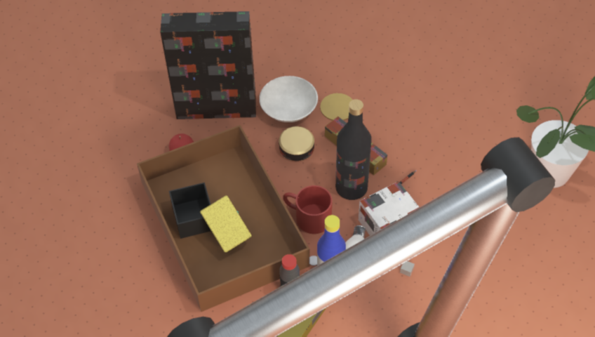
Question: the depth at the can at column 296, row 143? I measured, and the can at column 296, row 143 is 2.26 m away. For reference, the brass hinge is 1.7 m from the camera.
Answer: 2.26 m from the camera.

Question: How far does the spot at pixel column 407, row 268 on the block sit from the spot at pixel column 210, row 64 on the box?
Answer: 0.65 m

